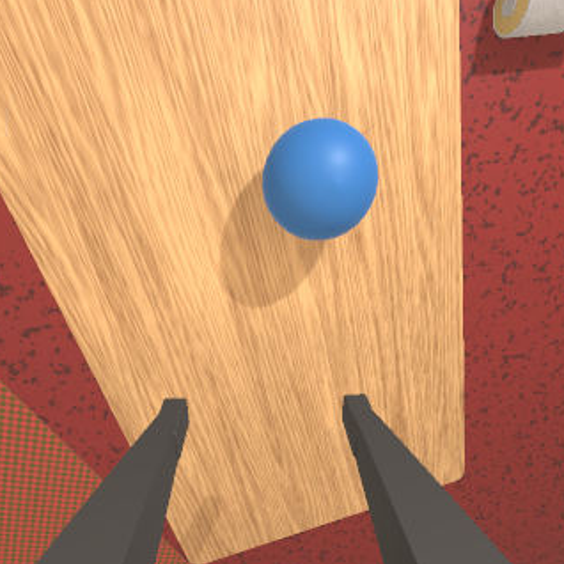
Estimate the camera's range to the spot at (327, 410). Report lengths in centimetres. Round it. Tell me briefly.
29 cm from the camera.
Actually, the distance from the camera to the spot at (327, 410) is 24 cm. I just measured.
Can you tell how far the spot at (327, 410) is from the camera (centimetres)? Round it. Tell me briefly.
24 cm from the camera.
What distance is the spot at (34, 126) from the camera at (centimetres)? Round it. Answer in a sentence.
It's 17 cm away.
